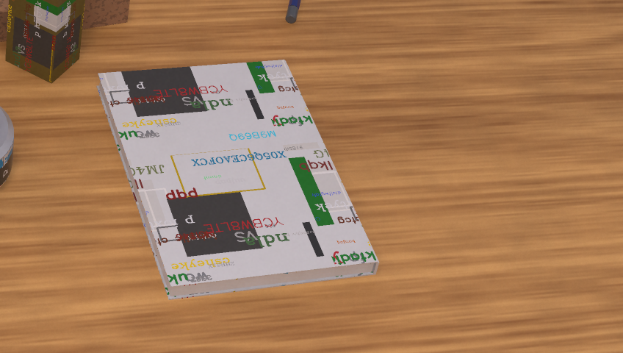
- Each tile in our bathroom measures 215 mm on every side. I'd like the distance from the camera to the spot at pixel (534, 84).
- 1268 mm
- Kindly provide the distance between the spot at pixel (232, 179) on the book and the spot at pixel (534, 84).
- 288 mm
